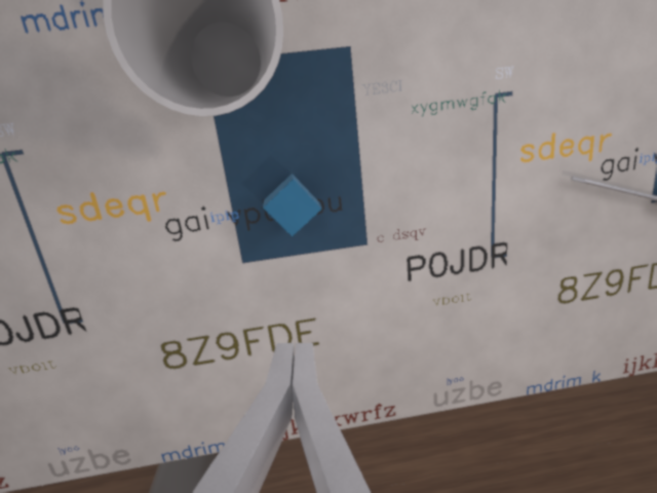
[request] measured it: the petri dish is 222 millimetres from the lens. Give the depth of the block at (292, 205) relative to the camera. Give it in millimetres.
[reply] About 257 millimetres
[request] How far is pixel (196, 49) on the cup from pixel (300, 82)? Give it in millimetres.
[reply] About 68 millimetres
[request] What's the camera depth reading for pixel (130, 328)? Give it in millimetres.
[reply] About 298 millimetres
